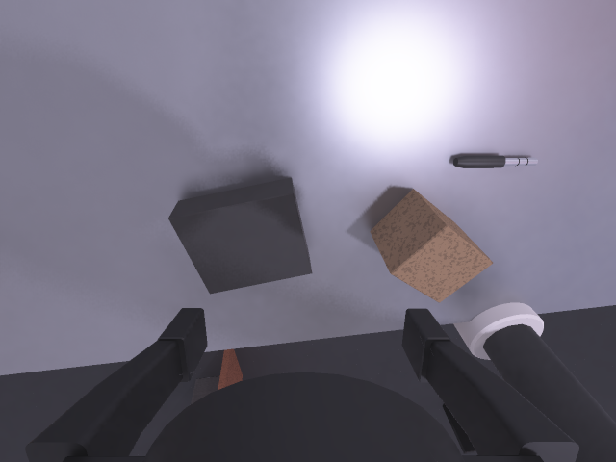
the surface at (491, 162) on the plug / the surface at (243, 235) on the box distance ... 0.2 metres
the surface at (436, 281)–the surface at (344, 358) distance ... 1.702 metres
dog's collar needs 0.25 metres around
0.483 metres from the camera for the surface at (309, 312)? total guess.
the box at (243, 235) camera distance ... 0.217 metres
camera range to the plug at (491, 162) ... 0.223 metres
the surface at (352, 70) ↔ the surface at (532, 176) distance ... 0.183 metres
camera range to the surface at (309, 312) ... 0.317 metres
